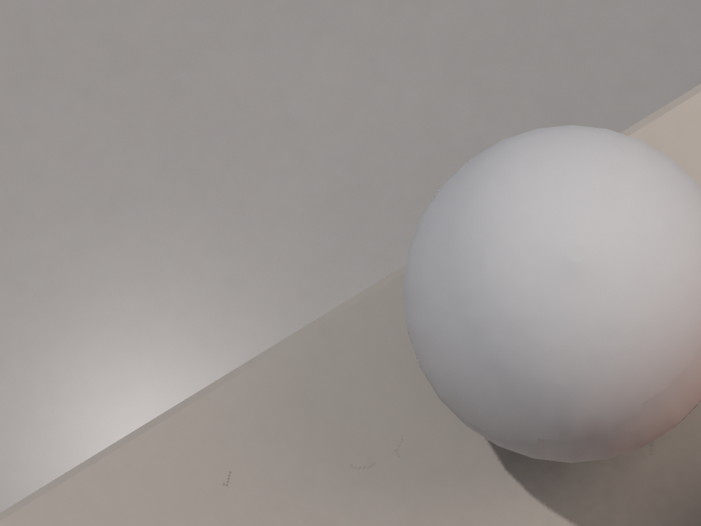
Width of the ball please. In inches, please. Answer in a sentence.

The span of the ball from edge to edge is 2.6 inches.

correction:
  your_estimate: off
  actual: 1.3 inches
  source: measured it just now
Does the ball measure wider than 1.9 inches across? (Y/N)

N

